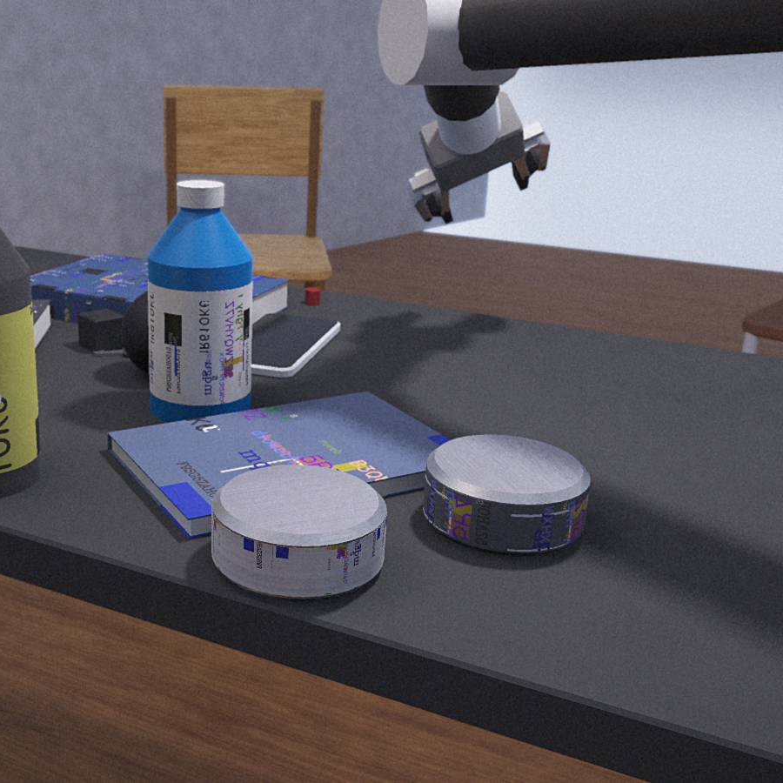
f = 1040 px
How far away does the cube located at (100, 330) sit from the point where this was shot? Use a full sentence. Along the camera's viewing axis, the cube located at (100, 330) is 81.5cm out.
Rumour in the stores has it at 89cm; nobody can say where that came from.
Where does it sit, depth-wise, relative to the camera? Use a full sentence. Relative to the camera, the cube located at (100, 330) sits at a depth of 81.5cm.
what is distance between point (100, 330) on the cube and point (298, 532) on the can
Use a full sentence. Measured in 3D, the distance from point (100, 330) on the cube to point (298, 532) on the can is 39.3cm.
